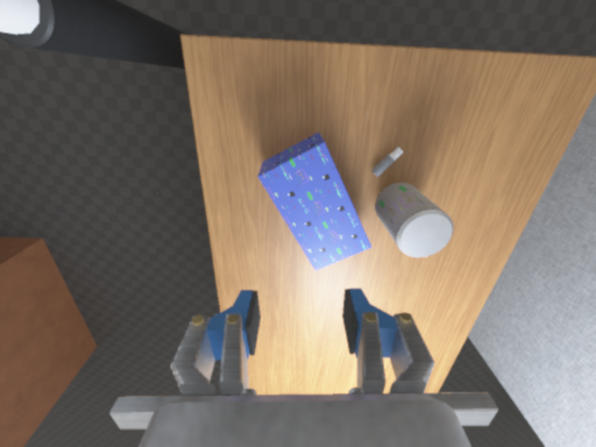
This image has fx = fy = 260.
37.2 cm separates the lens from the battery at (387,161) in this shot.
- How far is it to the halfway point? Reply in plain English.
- That would be 18.6 cm.
